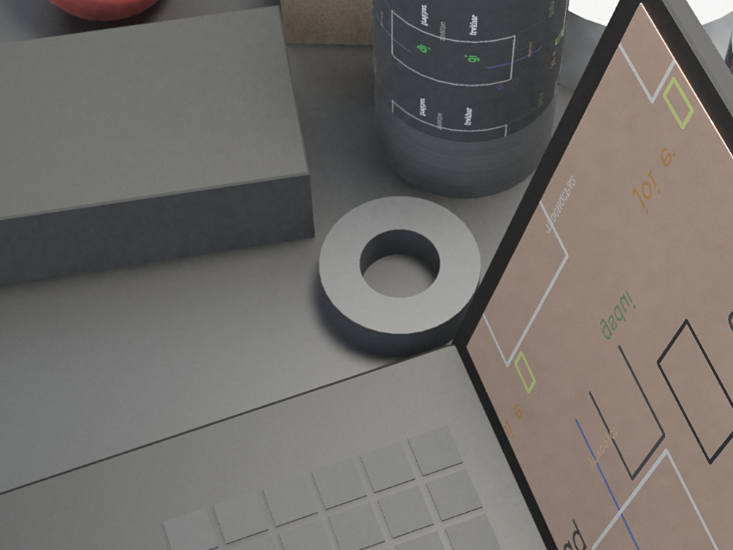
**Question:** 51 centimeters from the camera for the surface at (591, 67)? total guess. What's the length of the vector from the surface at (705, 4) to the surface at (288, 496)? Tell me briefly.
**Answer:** About 26.7 centimeters.

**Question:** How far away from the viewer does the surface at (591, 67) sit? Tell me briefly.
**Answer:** I'd say 49.8 centimeters.

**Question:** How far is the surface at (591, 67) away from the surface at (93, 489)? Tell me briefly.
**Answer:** That's roughly 24.2 centimeters.

